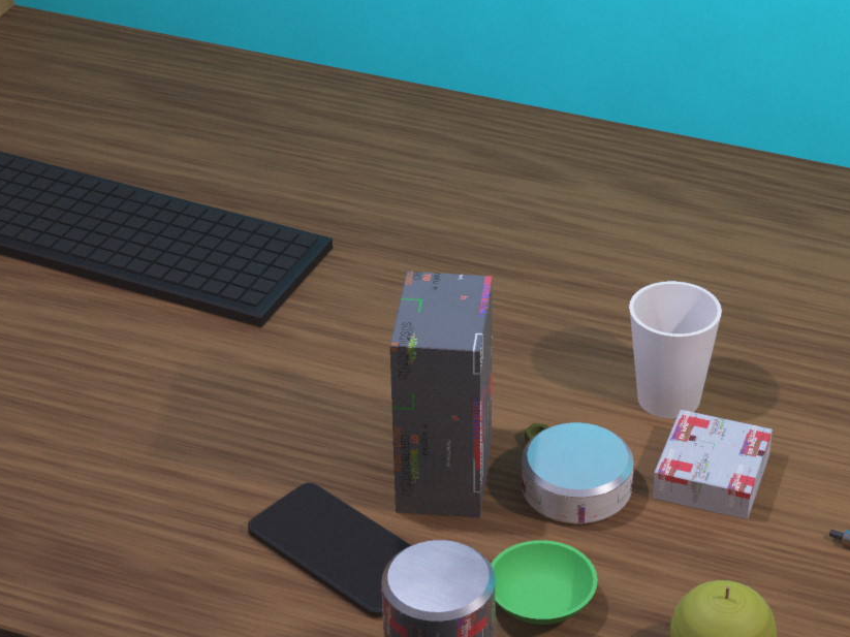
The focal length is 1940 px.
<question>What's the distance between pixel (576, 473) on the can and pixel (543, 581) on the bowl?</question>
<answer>They're about 0.09 meters apart.</answer>
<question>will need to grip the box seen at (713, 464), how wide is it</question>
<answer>Looks like 0.08 meters.</answer>
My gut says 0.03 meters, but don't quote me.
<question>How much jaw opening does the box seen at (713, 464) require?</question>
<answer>I'd put it at 0.08 meters.</answer>
